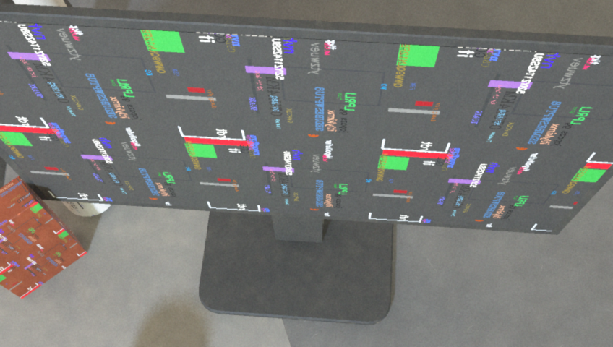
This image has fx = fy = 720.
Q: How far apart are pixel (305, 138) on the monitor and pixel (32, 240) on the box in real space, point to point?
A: around 0.348 metres
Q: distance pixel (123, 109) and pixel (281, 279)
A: around 0.34 metres
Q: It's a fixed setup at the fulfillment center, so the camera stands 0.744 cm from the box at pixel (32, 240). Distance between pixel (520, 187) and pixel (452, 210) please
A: around 0.081 metres
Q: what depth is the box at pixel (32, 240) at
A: That 0.744 cm doesn't fit this picture. I'd estimate 0.744 metres.
